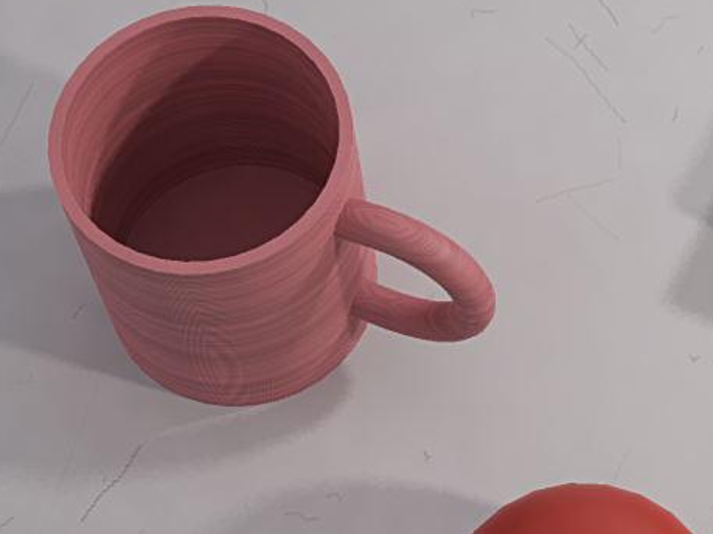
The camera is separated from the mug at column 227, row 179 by 621 millimeters.
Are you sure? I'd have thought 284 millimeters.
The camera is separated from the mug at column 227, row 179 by 621 millimeters.
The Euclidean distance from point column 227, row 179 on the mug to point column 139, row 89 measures 54 millimeters.
